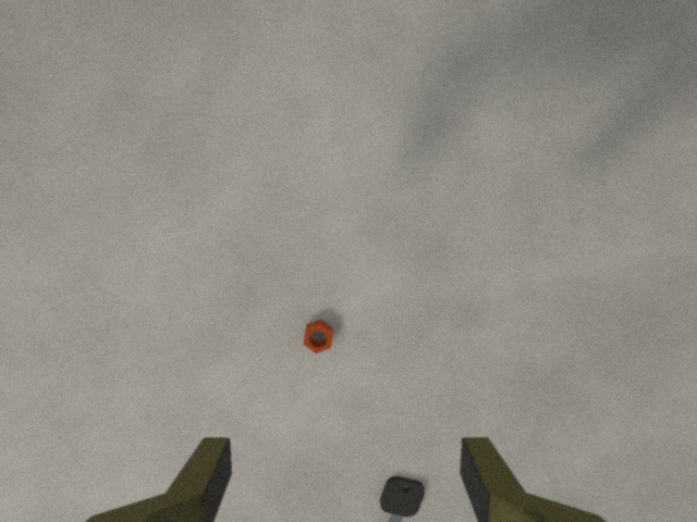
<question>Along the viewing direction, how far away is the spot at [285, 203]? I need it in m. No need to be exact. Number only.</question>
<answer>0.2</answer>
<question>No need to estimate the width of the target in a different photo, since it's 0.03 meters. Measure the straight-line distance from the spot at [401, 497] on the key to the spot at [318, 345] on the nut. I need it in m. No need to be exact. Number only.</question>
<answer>0.1</answer>
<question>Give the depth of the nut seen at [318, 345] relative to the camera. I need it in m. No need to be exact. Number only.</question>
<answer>0.21</answer>
